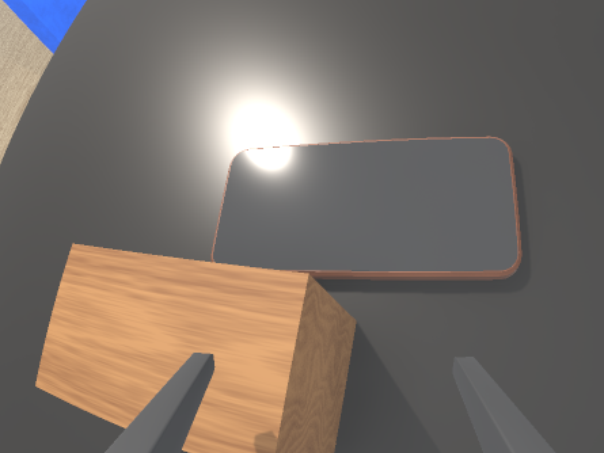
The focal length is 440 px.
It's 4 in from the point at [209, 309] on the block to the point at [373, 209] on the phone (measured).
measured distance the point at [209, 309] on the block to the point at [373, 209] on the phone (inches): 4
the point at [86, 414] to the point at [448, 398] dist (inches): 8
